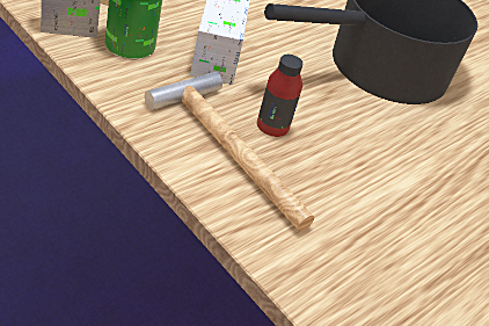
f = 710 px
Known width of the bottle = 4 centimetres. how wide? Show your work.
Actual size = 4.0 cm (given)
So the width is 4.0 cm.
